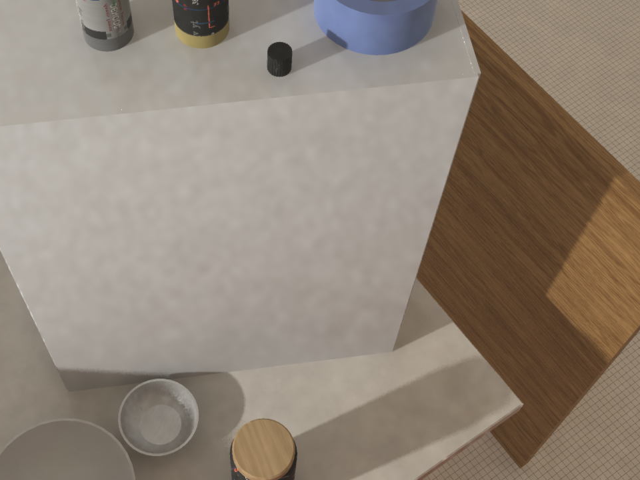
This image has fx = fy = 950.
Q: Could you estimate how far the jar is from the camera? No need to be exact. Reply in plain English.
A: Around 107 centimetres.
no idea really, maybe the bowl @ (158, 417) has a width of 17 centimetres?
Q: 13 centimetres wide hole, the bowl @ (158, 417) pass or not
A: yes
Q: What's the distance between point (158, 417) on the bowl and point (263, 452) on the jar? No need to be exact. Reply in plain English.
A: My estimate is 22 centimetres.
